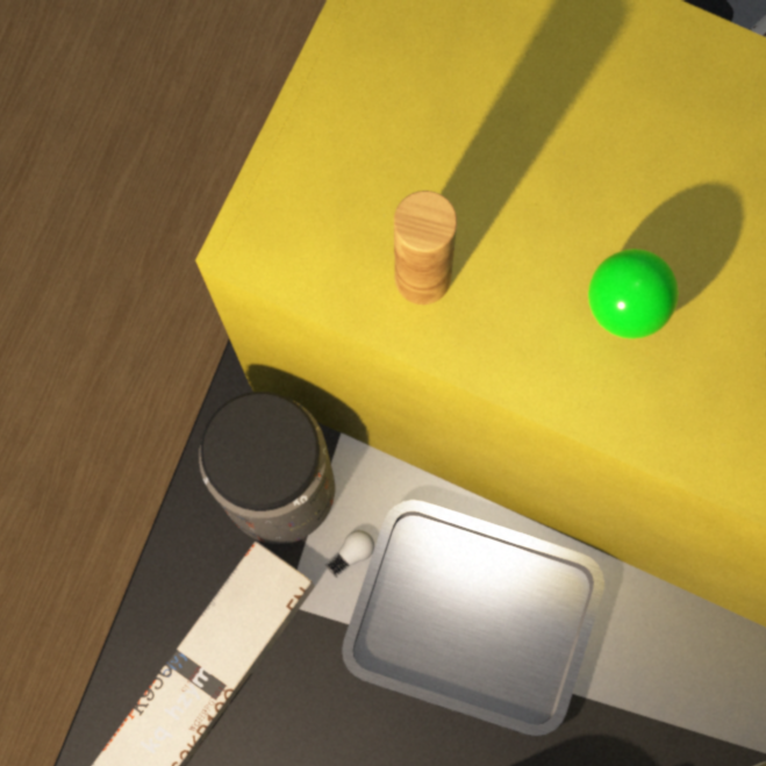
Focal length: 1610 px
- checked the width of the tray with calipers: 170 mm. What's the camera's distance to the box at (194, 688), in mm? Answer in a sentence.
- The depth is 1156 mm.
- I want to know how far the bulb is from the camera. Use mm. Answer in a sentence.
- The camera is 1199 mm from the bulb.
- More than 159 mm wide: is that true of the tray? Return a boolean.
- true
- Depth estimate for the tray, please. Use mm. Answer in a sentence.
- The camera is 1210 mm from the tray.
